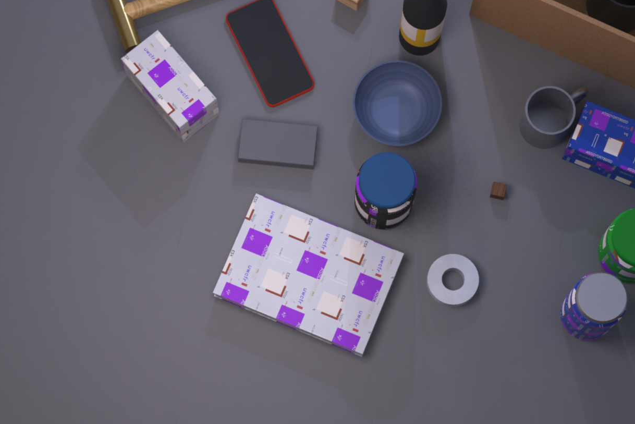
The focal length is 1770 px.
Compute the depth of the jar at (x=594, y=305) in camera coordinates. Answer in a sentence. Relative to the camera, the jar at (x=594, y=305) sits at a depth of 2.32 metres.
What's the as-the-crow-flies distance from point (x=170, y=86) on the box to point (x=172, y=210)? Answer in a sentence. Measured point to point, point (x=170, y=86) on the box and point (x=172, y=210) are 0.18 metres apart.
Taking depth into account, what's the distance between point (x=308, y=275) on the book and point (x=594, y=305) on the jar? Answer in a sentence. Taking depth into account, point (x=308, y=275) on the book and point (x=594, y=305) on the jar are 0.4 metres apart.
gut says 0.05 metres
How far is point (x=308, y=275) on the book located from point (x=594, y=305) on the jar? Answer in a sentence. Point (x=308, y=275) on the book and point (x=594, y=305) on the jar are 0.4 metres apart.
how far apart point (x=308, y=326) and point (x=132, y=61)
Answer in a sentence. A string stretched from point (x=308, y=326) to point (x=132, y=61) would measure 0.44 metres.
